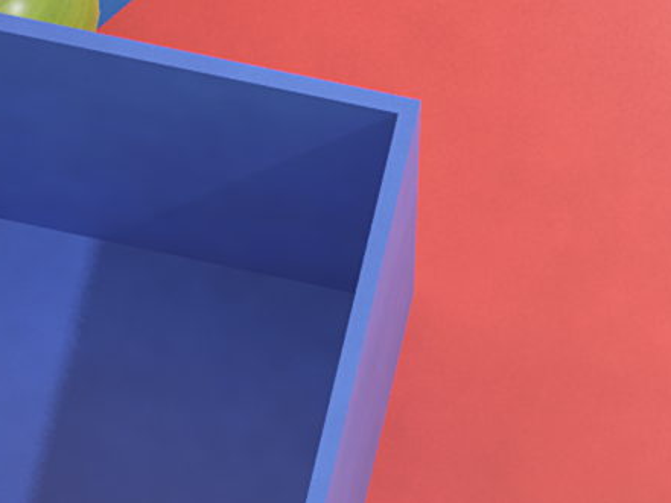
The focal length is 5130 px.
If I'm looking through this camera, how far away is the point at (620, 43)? ~1.69 metres
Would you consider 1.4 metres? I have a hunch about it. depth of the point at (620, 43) ~1.69 metres
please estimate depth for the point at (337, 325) ~1.65 metres
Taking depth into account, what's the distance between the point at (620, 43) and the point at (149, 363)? ~0.19 metres
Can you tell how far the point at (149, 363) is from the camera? ~1.65 metres
